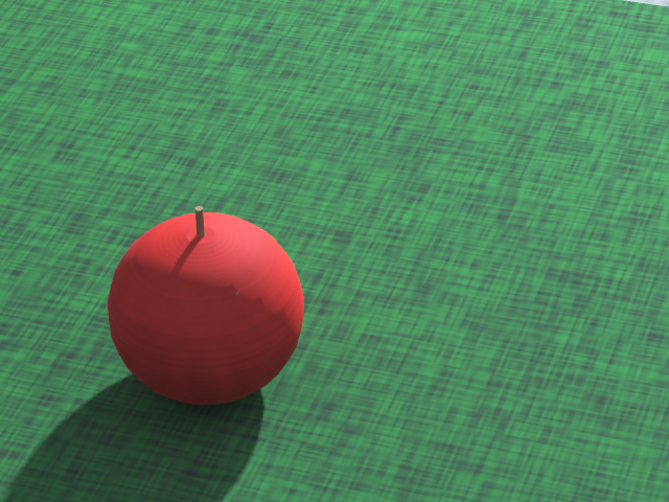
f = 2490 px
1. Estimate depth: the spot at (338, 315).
Approx. 0.826 metres
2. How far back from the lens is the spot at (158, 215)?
Approx. 0.875 metres
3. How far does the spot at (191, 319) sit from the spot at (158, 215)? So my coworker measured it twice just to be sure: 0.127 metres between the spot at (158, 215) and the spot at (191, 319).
0.127 metres
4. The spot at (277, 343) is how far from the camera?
Approx. 0.766 metres
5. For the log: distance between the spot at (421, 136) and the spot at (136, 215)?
Approx. 0.112 metres
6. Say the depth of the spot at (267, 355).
Approx. 0.765 metres
